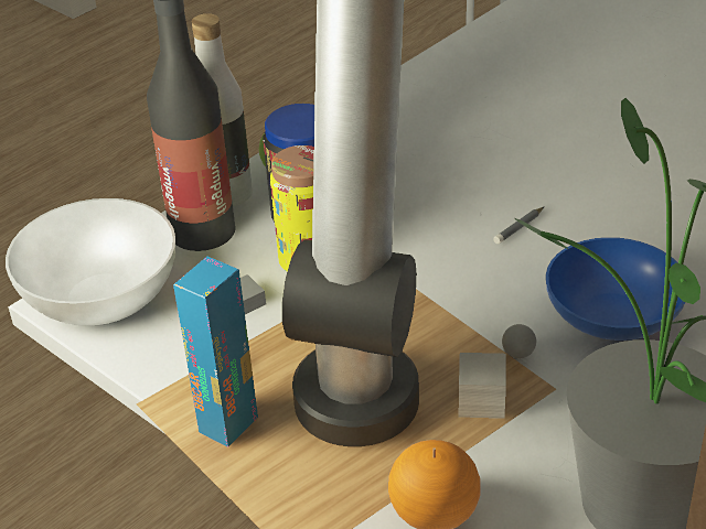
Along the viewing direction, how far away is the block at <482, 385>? Approximately 1.19 metres
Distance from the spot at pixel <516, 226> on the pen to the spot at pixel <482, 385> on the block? Approximately 0.3 metres
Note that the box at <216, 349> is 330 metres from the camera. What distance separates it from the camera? That 330 metres doesn't fit this picture. I'd estimate 1.13 metres.
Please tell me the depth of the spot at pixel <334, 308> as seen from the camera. Approximately 1.11 metres
